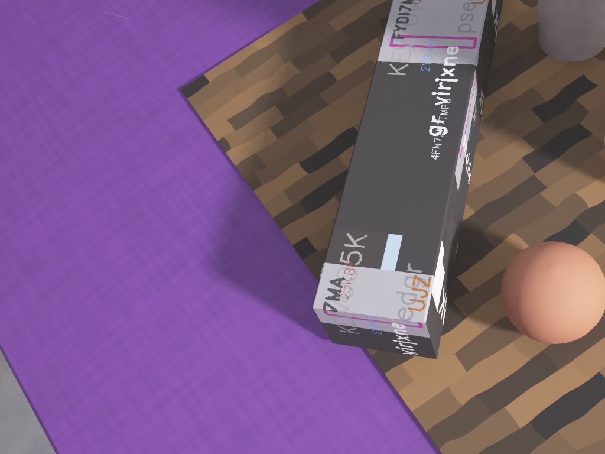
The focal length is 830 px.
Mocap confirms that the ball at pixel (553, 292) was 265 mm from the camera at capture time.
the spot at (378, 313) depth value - 275 mm.
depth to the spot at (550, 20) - 332 mm.
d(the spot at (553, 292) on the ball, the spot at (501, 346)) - 38 mm.
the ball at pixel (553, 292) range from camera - 265 mm.
